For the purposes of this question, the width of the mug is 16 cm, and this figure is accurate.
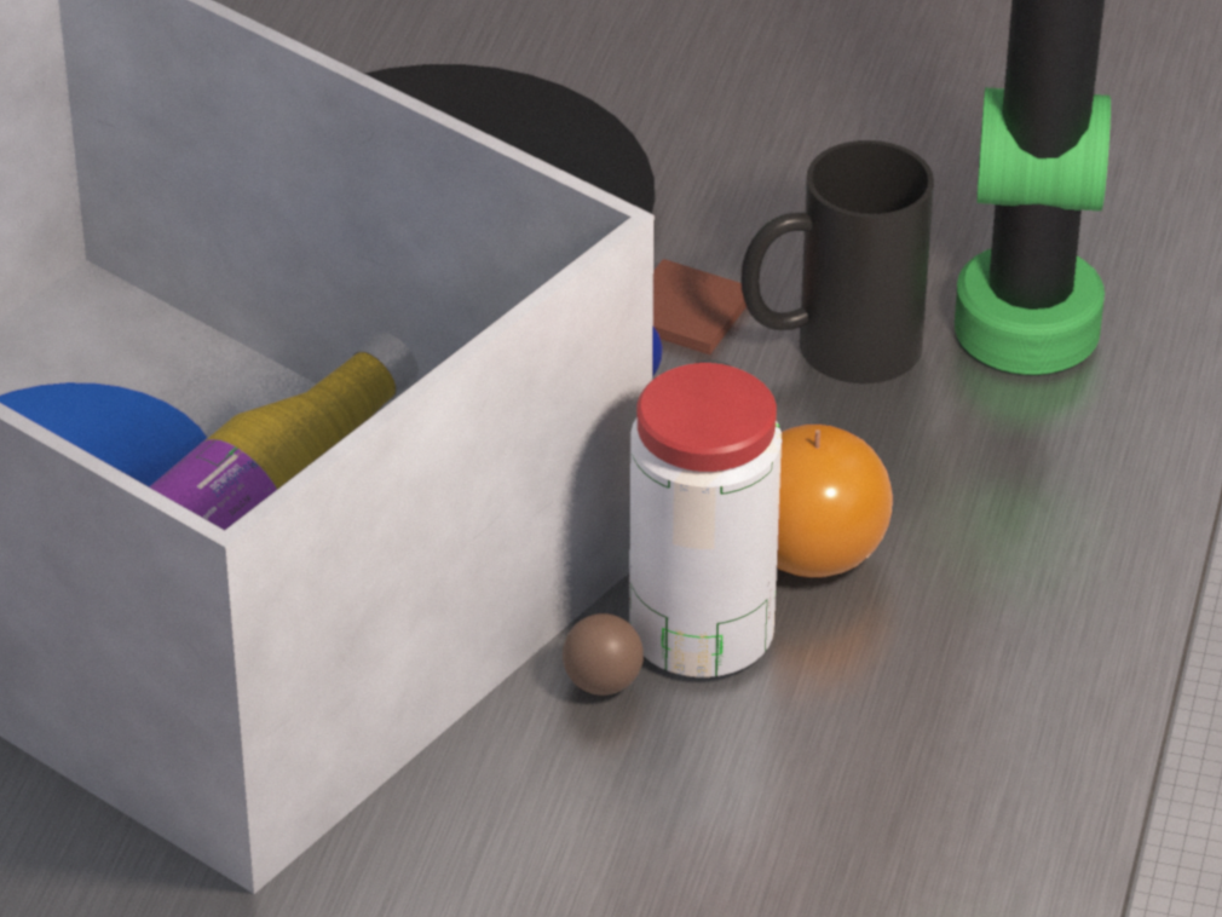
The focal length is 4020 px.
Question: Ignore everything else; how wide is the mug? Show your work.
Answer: True span = 16.0 cm (from the question)
Answer: 16.0 cm
